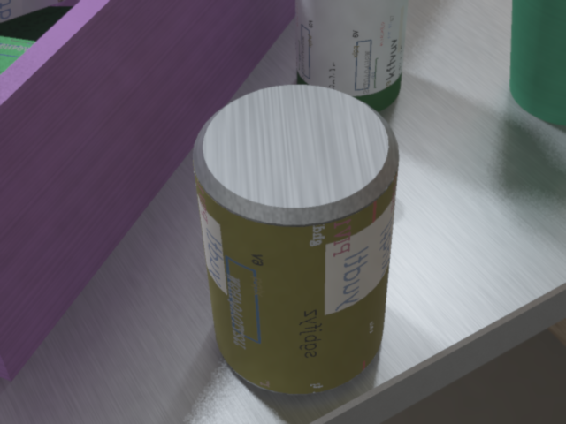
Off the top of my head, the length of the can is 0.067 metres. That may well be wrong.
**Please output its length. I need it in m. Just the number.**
0.126

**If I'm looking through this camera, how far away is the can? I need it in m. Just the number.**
0.306

